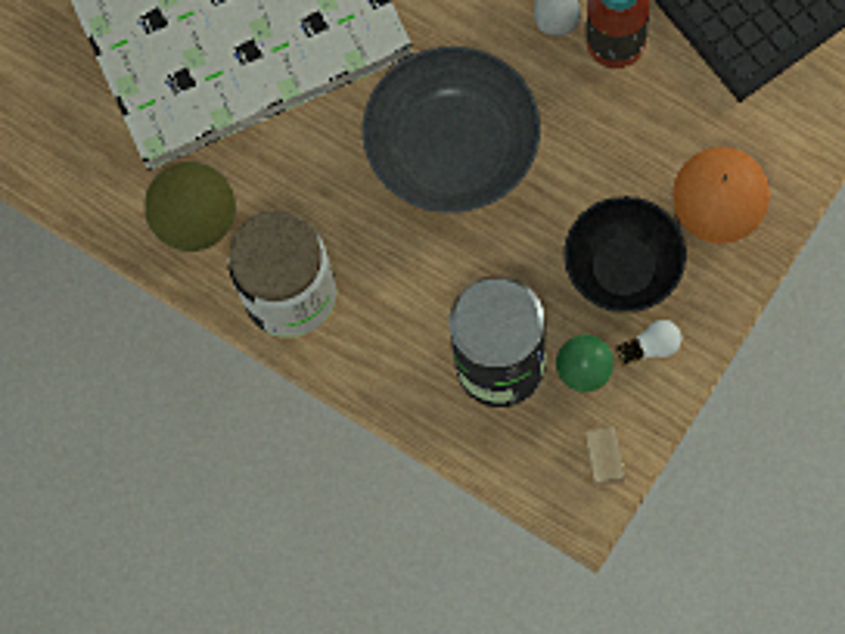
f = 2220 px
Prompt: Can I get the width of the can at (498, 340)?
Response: 0.06 metres

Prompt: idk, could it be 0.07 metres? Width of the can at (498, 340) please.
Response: 0.06 metres

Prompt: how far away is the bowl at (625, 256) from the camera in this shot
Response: 1.67 metres

